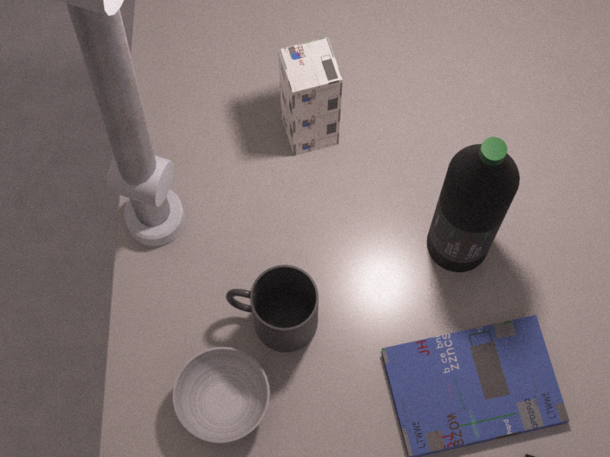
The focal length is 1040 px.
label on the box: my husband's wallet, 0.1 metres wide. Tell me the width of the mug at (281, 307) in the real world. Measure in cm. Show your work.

Depth ≈ 136.5 cm
Edges: (254, 328), (313, 279)
Span in pixels = √((313 - 254)² + (328 - 279)²) = 77 px
True span = depth · span in pixels / focal length = 136.5 · 77 / 1040 = 10.1 cm
